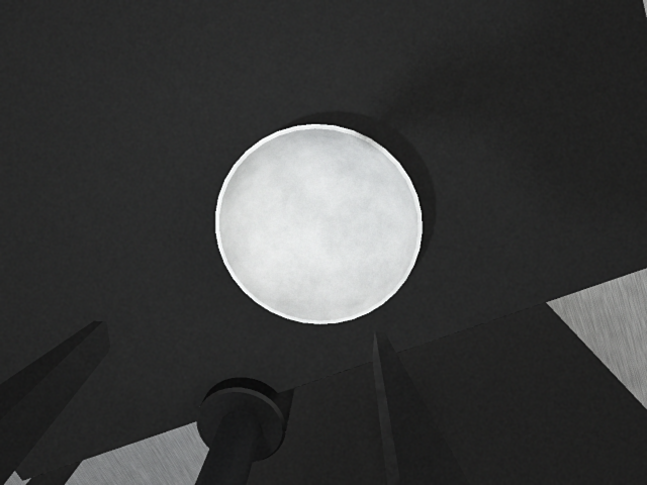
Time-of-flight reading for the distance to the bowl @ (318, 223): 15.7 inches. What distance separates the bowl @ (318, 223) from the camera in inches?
15.7
